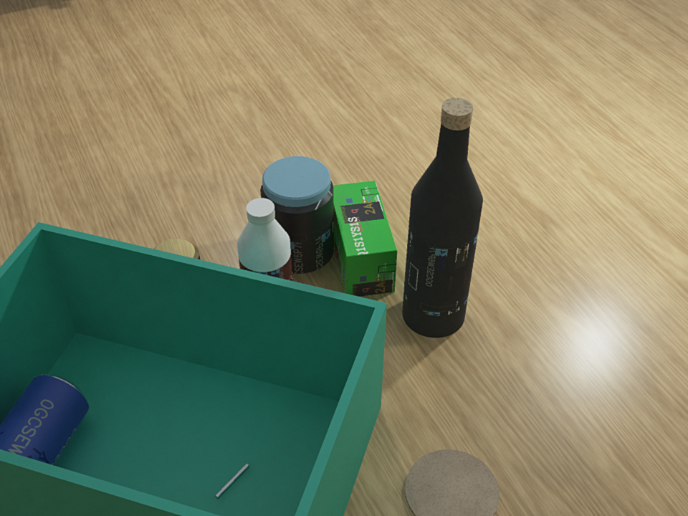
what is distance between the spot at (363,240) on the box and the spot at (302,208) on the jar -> Roughly 3.3in.
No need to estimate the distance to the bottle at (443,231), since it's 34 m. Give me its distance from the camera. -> Roughly 34.3in. The 34 m figure must have the wrong number or unit.
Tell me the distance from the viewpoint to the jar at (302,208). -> Roughly 38.9in.
